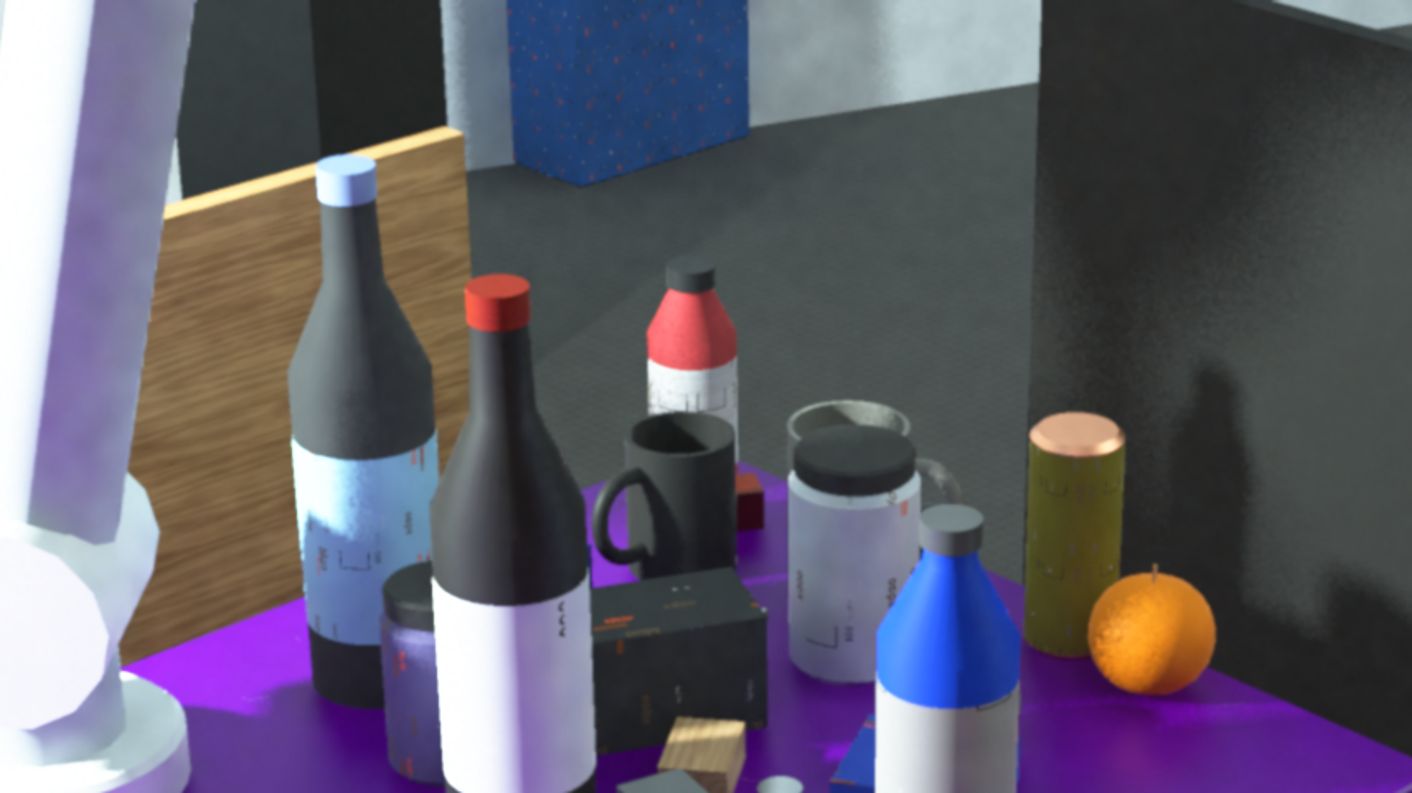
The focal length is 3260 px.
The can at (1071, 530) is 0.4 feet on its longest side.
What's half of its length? 0.2 feet
